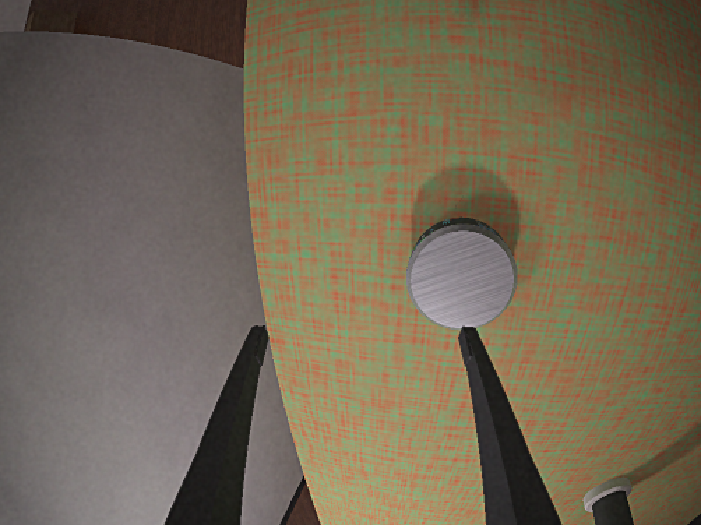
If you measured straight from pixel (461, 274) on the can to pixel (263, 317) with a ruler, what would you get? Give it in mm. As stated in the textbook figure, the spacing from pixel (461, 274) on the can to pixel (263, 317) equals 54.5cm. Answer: 545
